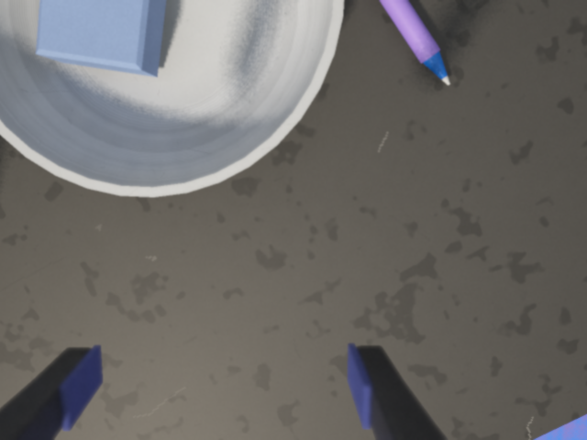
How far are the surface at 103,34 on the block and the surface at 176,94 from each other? About 33 mm apart.
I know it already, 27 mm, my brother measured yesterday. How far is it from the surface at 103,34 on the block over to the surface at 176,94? No need to estimate: it's 27 mm.
